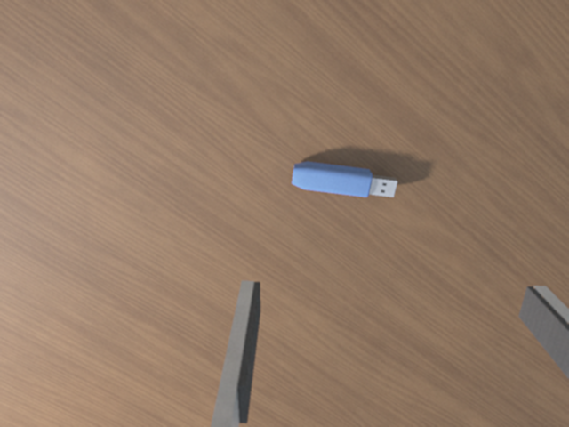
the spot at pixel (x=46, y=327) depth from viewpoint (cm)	25
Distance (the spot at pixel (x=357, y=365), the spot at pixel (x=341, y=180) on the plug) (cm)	13
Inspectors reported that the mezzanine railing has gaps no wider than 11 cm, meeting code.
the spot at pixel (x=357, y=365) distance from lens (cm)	25
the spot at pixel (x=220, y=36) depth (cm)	18
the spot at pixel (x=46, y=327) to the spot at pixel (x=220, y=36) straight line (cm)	20
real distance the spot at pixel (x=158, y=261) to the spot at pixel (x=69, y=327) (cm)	8
